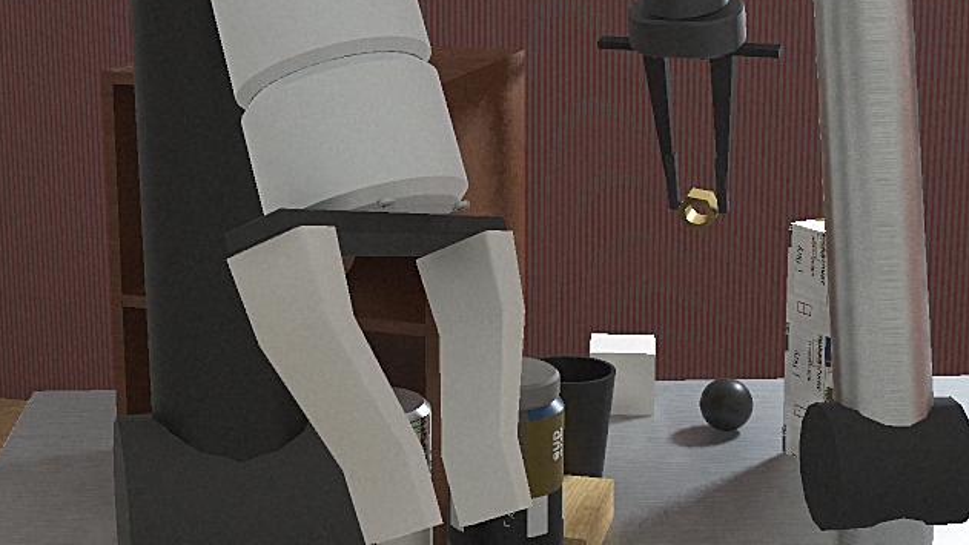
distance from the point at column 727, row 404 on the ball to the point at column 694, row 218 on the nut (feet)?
0.5 feet
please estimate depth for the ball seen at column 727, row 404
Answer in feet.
4.5 feet
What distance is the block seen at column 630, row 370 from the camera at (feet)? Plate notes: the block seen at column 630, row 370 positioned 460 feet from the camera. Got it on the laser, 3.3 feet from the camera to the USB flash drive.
It looks closer to 4.6 feet, so I'd double-check that 460 feet.
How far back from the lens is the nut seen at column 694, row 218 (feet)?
4.3 feet
